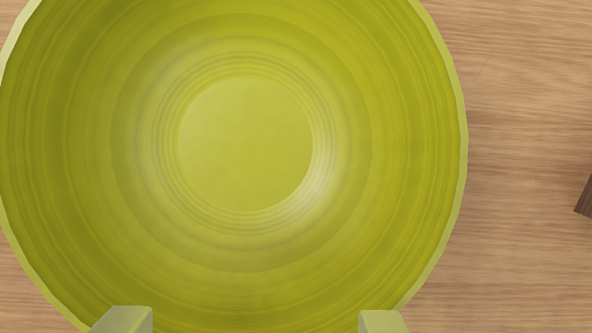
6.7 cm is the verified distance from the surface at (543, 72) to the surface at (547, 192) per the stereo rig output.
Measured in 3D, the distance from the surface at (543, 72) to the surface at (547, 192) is 6.7 cm.
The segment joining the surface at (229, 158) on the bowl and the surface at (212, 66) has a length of 4.7 cm.
